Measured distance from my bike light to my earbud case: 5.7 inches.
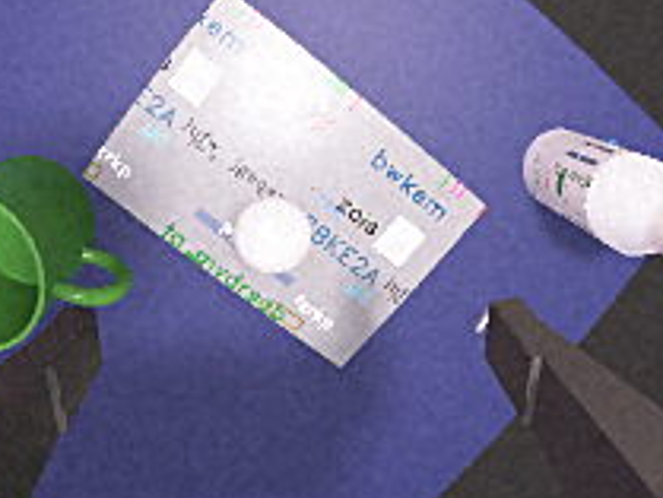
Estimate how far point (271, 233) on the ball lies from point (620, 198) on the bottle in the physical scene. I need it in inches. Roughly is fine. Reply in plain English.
I'd say 7 inches.

